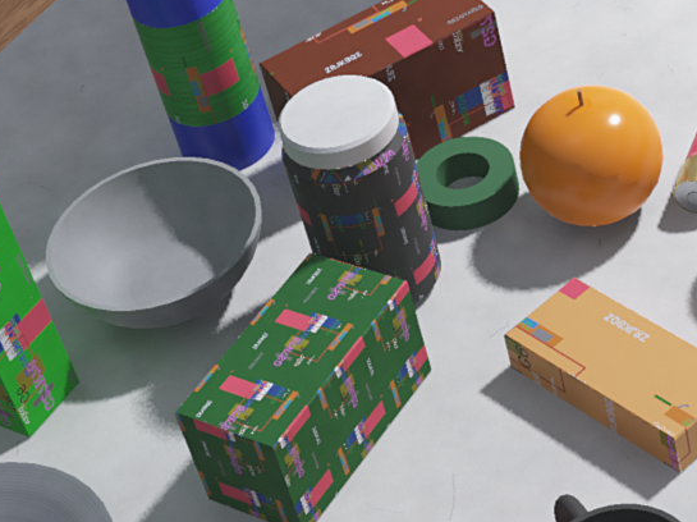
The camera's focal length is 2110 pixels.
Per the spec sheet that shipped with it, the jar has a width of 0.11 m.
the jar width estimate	0.11 m
